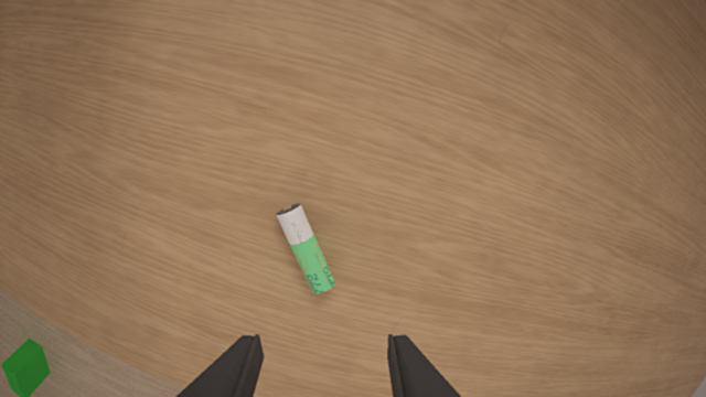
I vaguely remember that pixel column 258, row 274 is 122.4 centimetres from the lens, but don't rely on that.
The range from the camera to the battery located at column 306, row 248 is 22.9 centimetres.
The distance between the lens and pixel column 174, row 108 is 21.8 centimetres.
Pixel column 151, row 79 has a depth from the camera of 21.1 centimetres.
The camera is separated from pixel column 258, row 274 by 25.2 centimetres.
